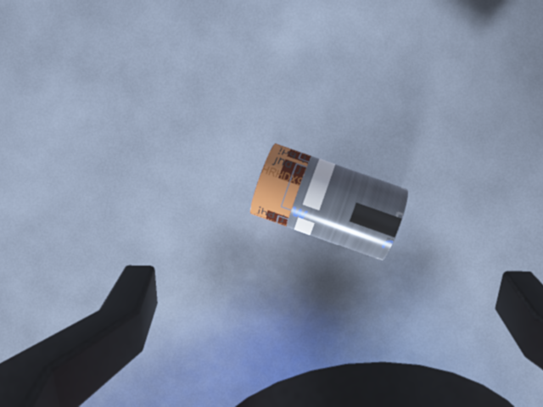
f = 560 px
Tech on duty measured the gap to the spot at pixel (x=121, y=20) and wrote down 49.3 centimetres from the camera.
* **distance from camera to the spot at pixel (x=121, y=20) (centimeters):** 49.3
